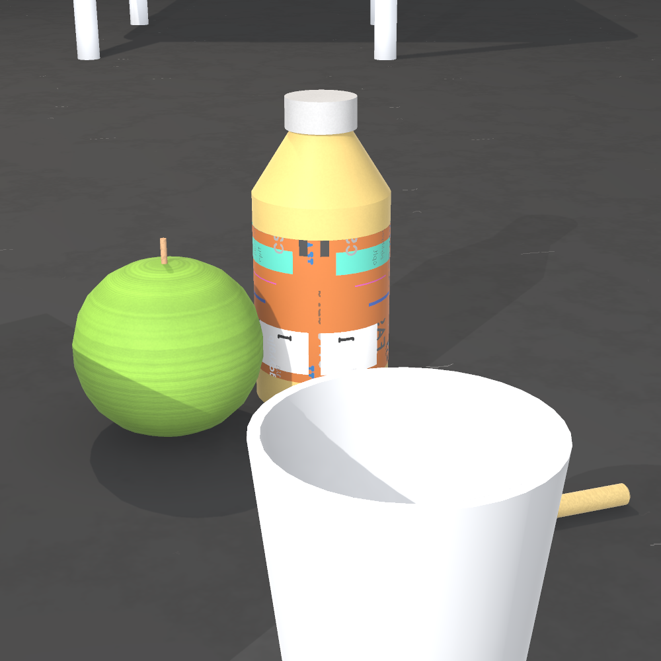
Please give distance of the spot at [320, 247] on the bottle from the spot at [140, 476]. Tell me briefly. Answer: 4.5 inches or so.
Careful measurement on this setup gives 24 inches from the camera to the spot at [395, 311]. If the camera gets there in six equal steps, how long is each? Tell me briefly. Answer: That would be 4 inches.
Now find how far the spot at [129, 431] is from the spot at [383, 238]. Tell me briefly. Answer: Straight line: 5.1 inches.
